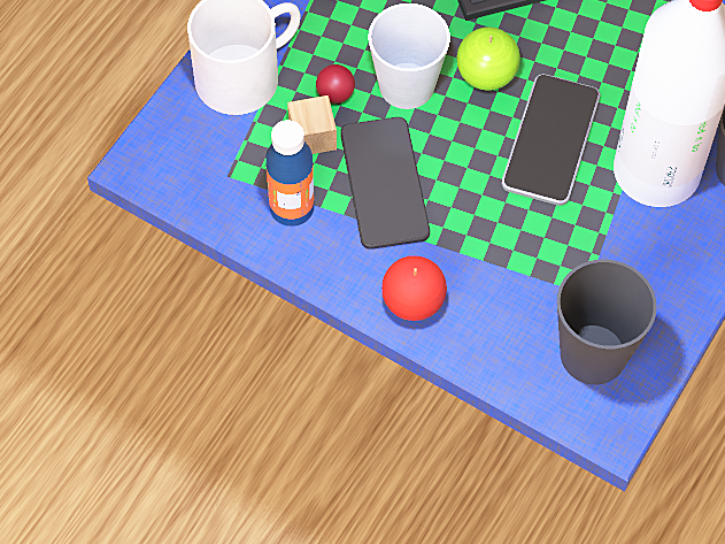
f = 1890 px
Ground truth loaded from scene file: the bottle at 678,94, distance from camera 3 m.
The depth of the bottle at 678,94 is 3 m.
